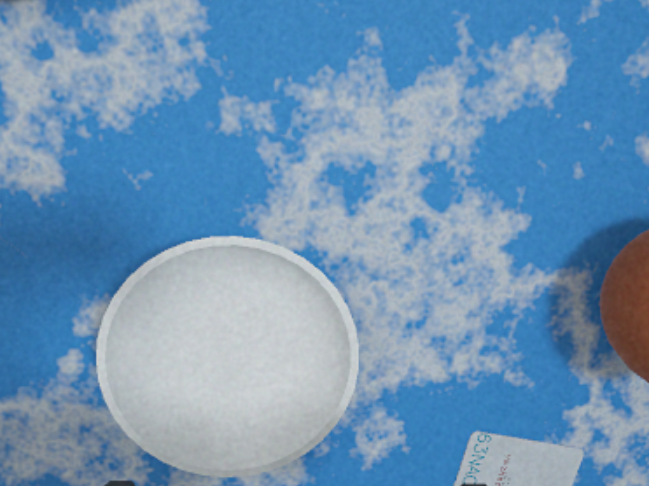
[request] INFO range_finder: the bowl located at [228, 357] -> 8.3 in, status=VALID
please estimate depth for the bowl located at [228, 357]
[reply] Depth: 8.3 in.
